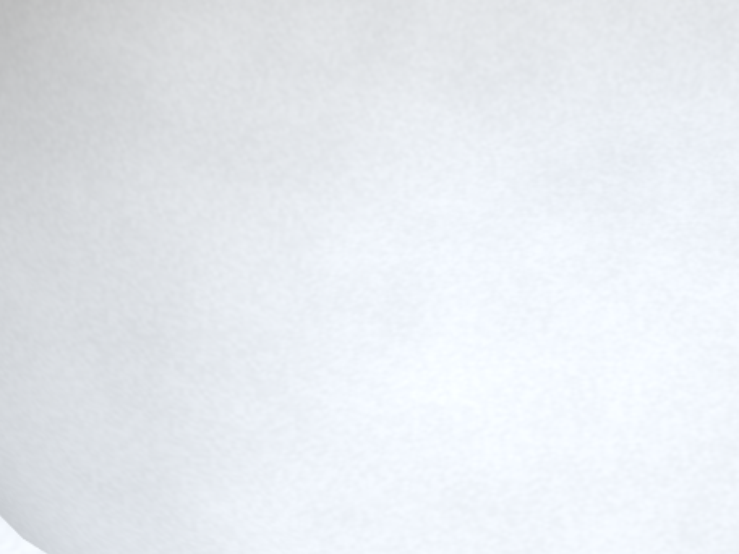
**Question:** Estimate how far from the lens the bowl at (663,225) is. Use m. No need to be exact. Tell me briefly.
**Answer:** Somewhere near 0.27 m.

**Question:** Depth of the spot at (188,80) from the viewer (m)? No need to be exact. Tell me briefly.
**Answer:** Approximately 0.27 m.

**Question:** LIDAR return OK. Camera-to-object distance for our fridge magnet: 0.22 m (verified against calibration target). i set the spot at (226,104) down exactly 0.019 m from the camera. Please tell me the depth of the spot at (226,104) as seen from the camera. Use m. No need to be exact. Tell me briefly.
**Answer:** That 0.019 m doesn't fit this picture. I'd estimate 0.27 m.

